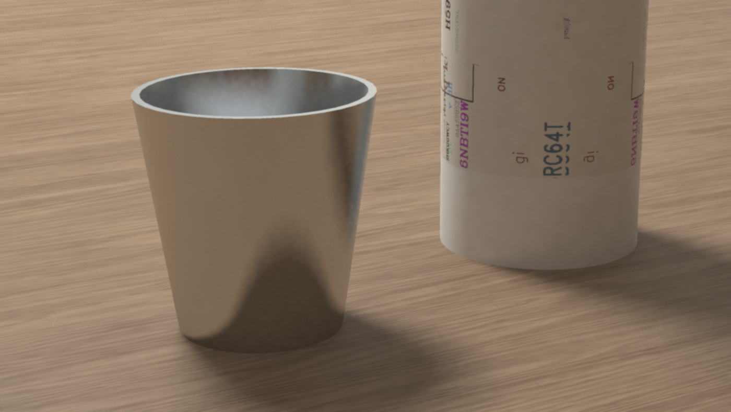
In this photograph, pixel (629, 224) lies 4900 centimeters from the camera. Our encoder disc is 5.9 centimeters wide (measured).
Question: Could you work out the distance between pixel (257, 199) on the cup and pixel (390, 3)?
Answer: 84.7 centimeters.

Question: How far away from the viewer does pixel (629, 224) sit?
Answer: I think there's been a mix-up: it looks like 63.2 centimeters, not 4900 centimeters.

